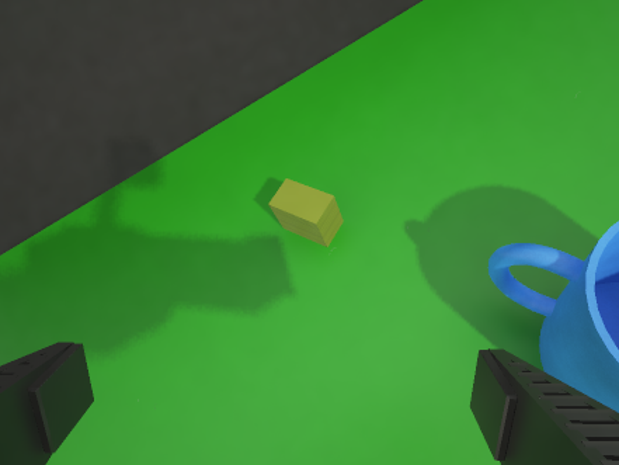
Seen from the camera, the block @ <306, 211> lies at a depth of 27.3 centimeters.
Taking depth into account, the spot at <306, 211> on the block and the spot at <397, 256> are 6.8 centimeters apart.
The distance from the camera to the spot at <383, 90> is 35.4 centimeters.
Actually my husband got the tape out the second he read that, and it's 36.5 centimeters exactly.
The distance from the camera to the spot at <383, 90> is 36.5 centimeters.
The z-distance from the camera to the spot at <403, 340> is 25.6 centimeters.
